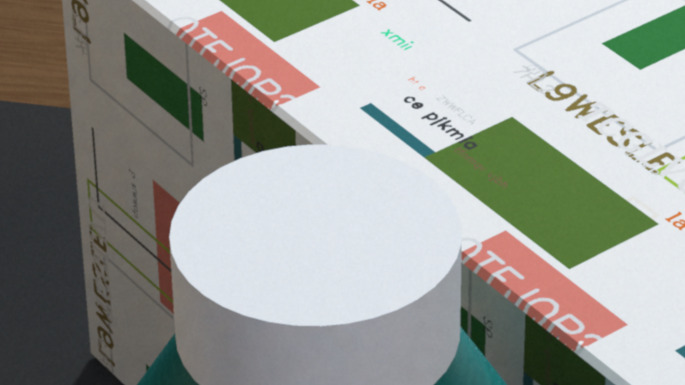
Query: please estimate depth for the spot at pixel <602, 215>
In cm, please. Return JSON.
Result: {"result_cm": 35.5}
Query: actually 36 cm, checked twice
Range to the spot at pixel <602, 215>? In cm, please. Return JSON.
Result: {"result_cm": 36}
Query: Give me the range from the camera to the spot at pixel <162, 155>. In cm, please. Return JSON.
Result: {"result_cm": 41.1}
